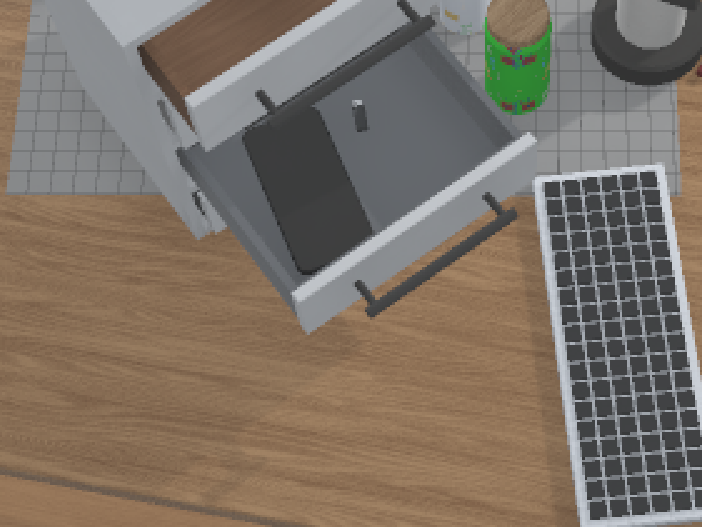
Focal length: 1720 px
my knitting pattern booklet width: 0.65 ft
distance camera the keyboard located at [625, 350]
The camera is separated from the keyboard located at [625, 350] by 5.2 ft.
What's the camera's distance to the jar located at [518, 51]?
The jar located at [518, 51] has a depth from the camera of 5.3 ft.
